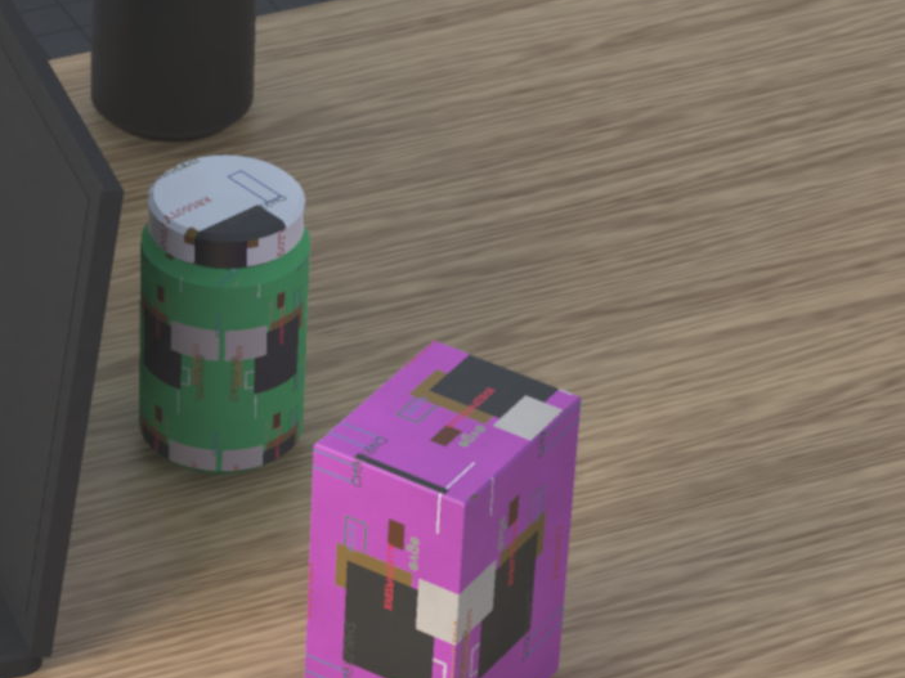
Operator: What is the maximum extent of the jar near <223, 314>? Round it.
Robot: 12 cm
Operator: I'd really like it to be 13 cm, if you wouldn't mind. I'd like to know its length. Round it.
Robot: 12 cm
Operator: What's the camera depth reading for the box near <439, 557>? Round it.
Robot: 146 cm
